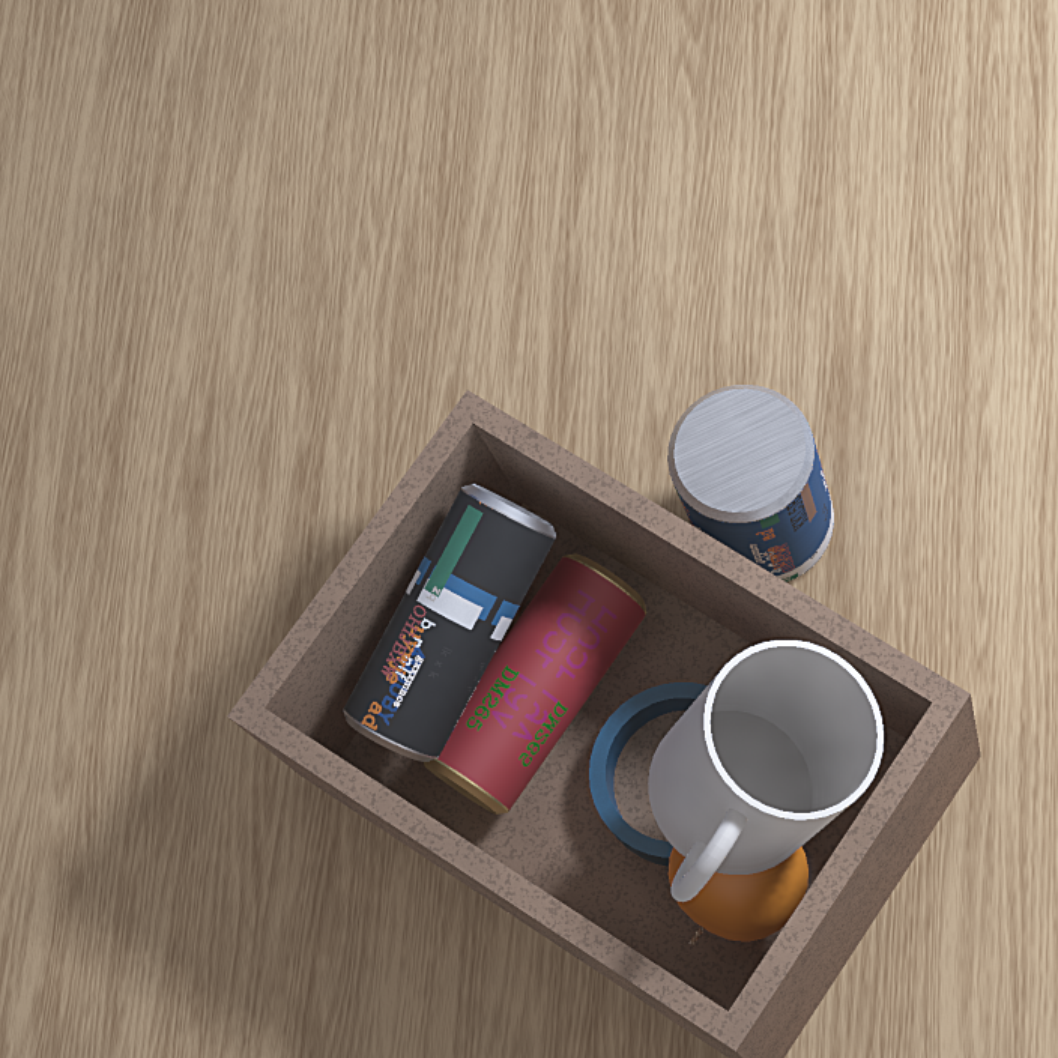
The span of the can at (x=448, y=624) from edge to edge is 0.05 metres.
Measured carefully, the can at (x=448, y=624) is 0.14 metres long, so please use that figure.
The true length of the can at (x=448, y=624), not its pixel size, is 0.14 metres.
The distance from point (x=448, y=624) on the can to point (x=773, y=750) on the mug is 0.18 metres.
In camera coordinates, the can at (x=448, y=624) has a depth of 1.29 metres.
